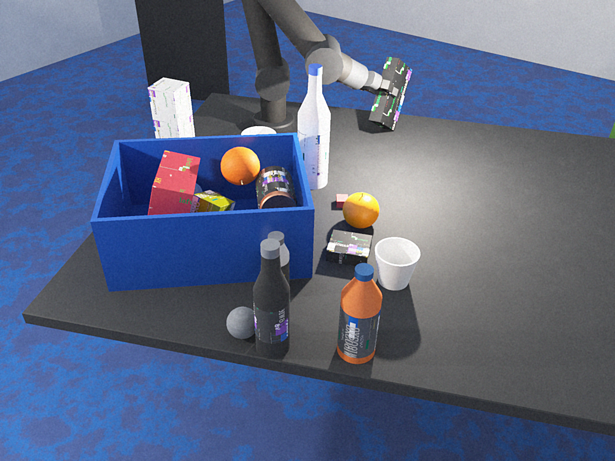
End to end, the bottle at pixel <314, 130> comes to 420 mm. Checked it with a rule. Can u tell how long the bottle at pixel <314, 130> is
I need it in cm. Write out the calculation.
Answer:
True size = 42.0 cm (given)
Answer: 42.0 cm
